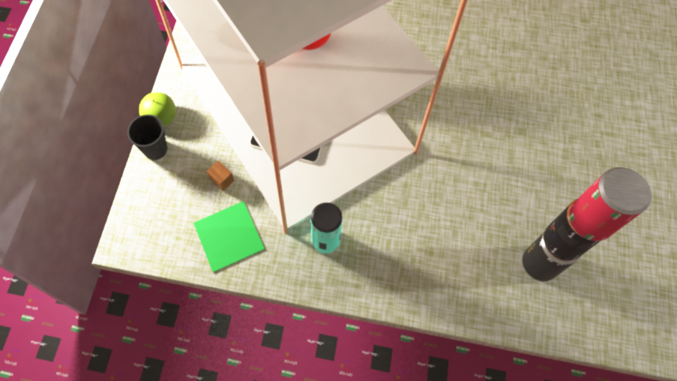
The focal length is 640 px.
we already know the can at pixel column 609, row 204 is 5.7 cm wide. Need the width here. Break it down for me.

Actual span: about 5.7 cm (as stated)
No estimate is needed, so the answer is 5.7 cm.
